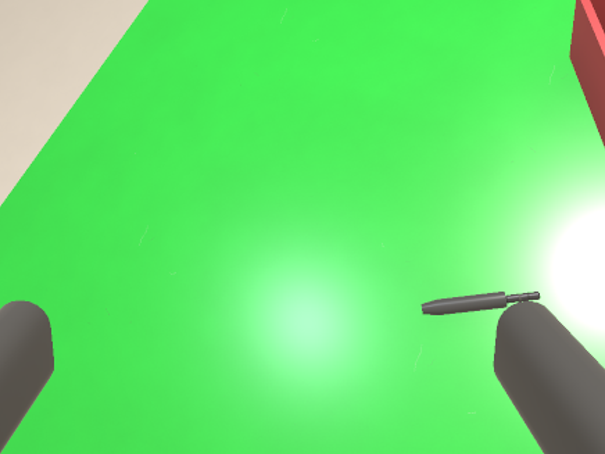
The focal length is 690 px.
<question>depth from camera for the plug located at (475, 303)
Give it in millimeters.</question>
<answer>The depth of the plug located at (475, 303) is 306 mm.</answer>
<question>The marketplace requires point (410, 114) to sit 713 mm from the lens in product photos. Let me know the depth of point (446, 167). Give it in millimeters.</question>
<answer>The camera depth at point (446, 167) is 348 mm.</answer>
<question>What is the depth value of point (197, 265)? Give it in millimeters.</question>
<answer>In camera coordinates, point (197, 265) has a depth of 357 mm.</answer>
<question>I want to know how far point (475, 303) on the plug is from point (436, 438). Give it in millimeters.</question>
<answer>Straight-line distance, point (475, 303) on the plug to point (436, 438): 59 mm.</answer>
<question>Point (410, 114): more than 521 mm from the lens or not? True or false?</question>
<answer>false</answer>
